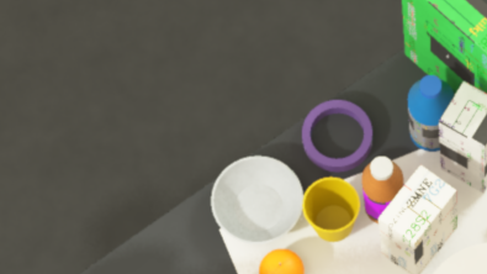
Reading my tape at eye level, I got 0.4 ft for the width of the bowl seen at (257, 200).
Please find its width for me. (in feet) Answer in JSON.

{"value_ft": 0.4}

